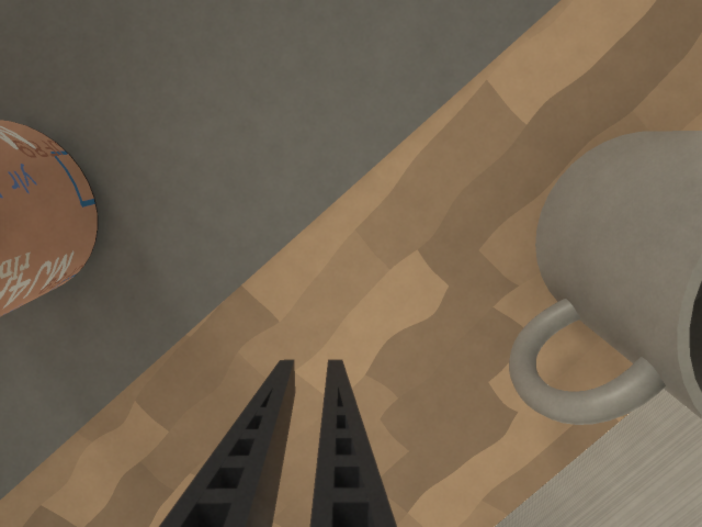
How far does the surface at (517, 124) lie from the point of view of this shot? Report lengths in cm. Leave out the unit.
19.9
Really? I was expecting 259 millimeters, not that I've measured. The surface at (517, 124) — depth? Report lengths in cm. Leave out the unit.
19.9
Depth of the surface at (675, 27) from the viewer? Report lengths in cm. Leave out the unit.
18.9
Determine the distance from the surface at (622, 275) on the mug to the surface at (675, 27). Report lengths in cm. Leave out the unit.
11.6
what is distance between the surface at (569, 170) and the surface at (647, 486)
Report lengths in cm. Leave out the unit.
40.3
